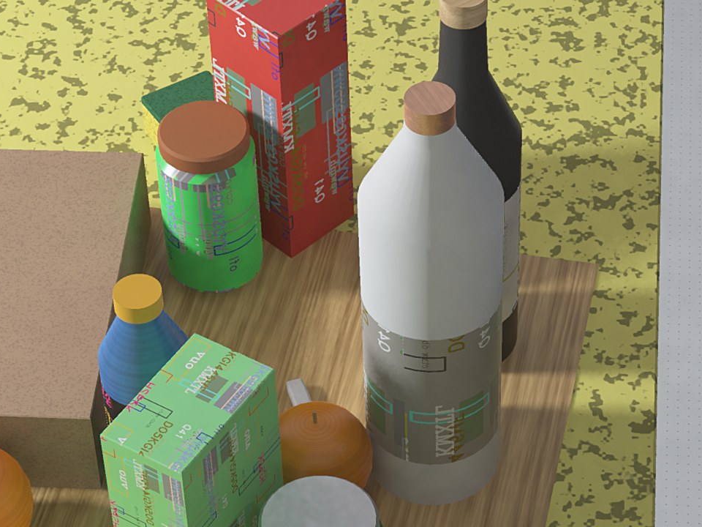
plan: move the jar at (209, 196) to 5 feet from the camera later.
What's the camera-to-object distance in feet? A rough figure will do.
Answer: It's 6 feet away.
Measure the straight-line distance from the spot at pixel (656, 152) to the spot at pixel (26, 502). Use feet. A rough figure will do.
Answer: Somewhere around 2 feet.
